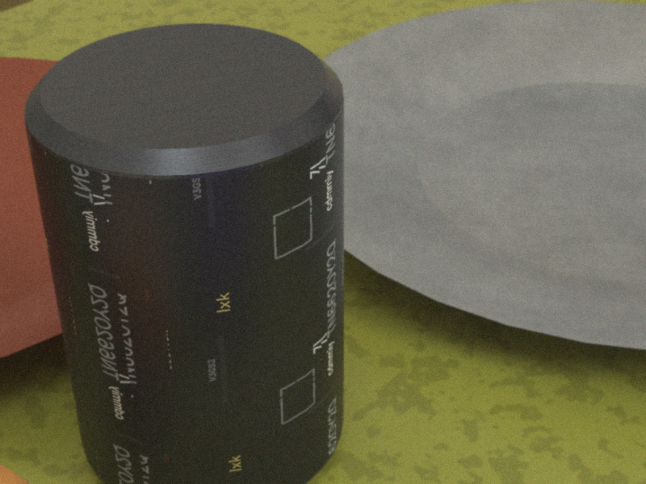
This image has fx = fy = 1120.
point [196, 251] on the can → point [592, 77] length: 30 centimetres
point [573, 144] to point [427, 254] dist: 11 centimetres
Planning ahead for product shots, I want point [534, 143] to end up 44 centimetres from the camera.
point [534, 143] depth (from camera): 45 centimetres
